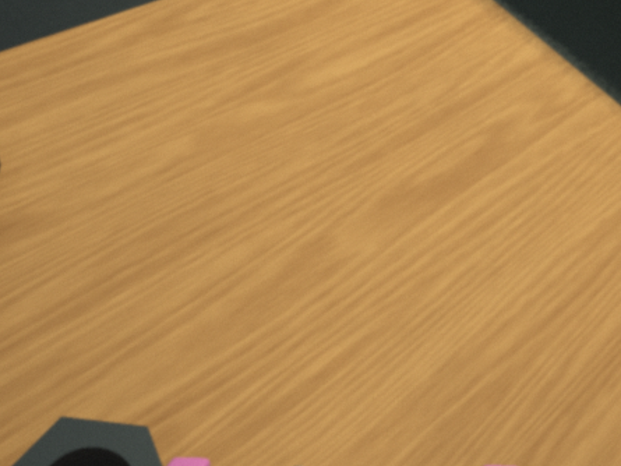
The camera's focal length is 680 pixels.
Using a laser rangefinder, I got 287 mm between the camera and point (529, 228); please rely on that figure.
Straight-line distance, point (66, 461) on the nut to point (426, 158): 188 mm.
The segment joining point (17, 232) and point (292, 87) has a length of 131 mm.
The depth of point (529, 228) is 287 mm.
